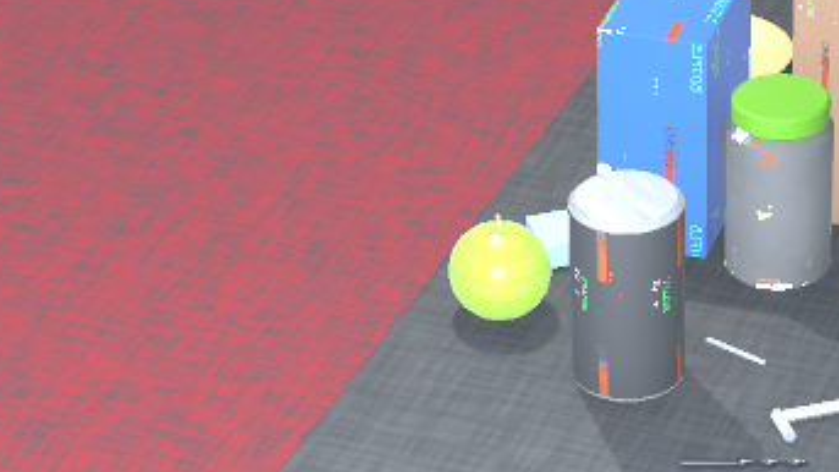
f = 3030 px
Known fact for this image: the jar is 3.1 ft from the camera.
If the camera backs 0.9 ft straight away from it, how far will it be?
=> 4 ft
